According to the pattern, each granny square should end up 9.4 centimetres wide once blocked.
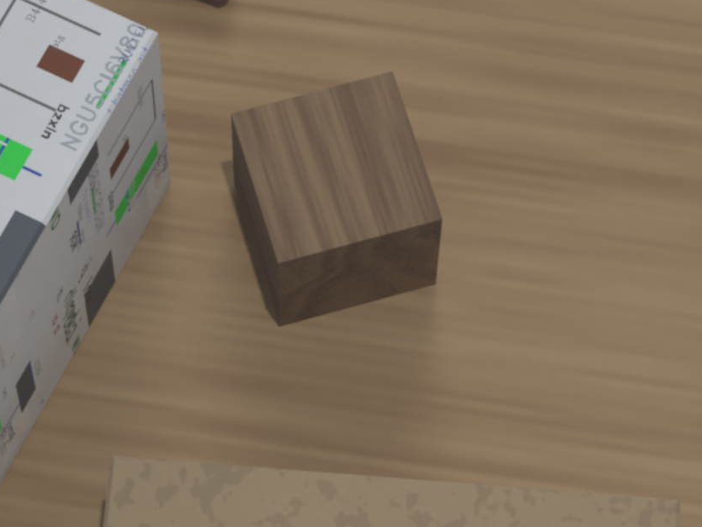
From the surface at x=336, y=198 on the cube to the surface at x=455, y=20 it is 7 centimetres.
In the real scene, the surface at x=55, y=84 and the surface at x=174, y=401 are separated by 8 centimetres, point to point.
